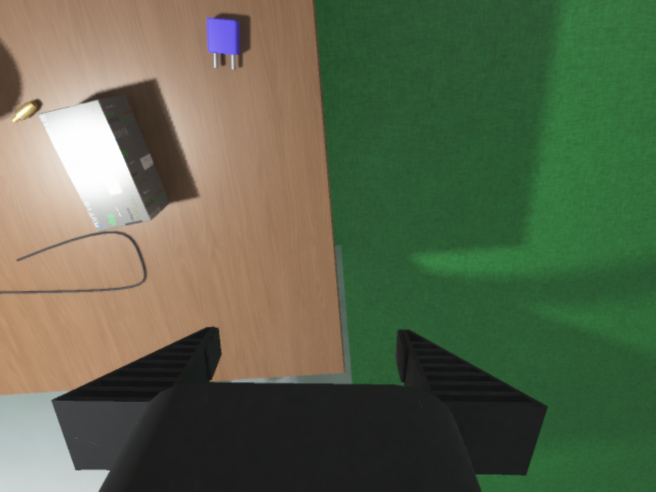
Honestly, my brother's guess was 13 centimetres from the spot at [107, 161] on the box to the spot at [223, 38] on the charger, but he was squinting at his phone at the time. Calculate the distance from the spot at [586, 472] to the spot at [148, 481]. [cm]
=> 251.1 cm.
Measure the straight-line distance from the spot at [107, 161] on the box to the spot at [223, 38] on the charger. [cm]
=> 18 cm.
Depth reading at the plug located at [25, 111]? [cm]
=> 44.2 cm.
